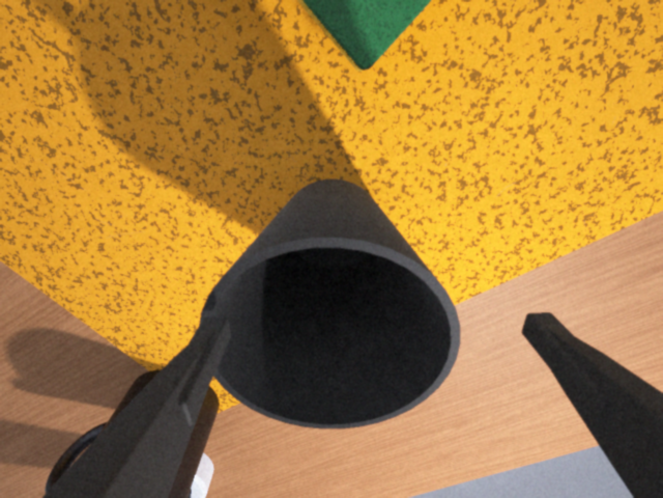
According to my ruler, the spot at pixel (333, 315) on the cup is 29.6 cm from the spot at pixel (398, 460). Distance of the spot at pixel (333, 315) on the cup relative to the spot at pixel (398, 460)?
29.6 cm
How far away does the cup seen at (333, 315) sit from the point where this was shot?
20.6 cm
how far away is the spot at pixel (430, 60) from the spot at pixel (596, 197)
15.2 cm
